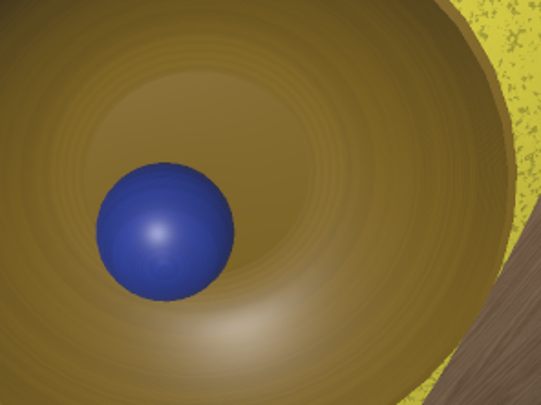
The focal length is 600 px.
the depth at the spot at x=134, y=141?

7.5 inches.

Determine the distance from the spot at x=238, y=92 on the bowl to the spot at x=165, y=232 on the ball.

2.1 inches.

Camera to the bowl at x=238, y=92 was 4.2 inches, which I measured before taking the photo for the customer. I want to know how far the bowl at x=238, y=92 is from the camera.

4.2 inches.

